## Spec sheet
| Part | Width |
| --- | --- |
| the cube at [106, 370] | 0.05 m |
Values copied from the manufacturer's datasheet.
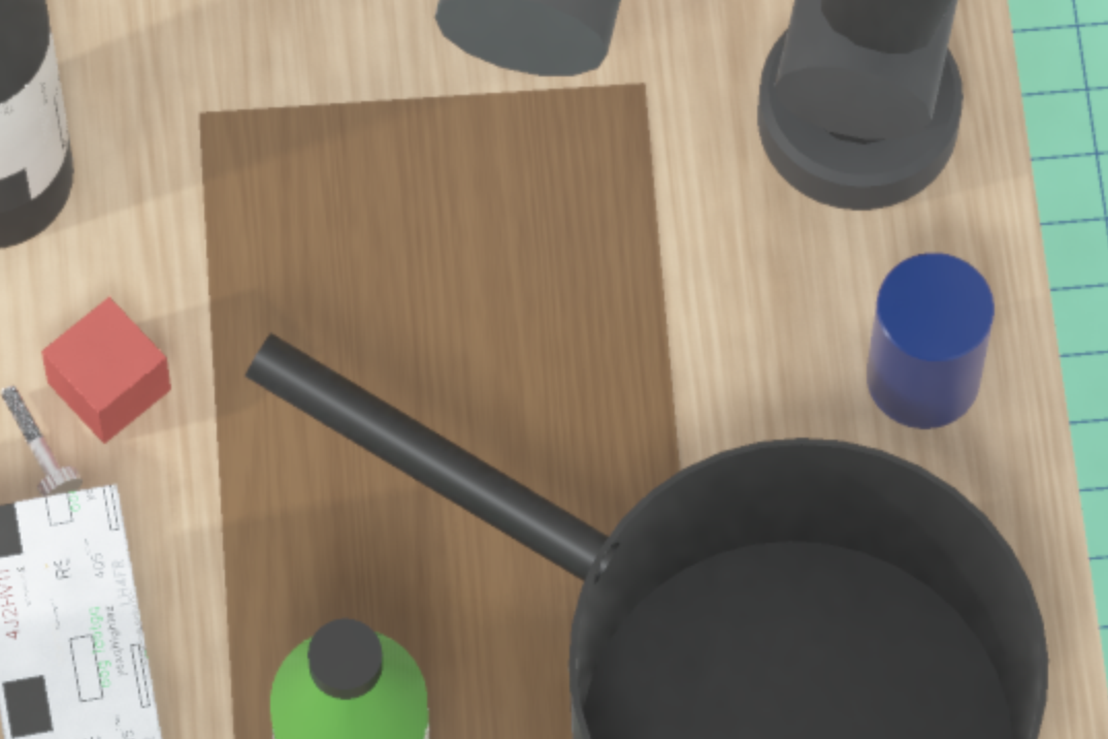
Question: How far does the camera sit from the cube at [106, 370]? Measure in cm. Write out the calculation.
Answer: Physical size ~ 5.0 cm (as stated)
Edge pixels: (66, 402), (147, 337)
Size in pixels = sqrt((147 - 66)**2 + (402 - 337)**2) = 104 px
Focal length ~ 5860 px
Distance = focal length * physical size / size in pixels = 5860 * 5.0 / 104 = 281.7 cm
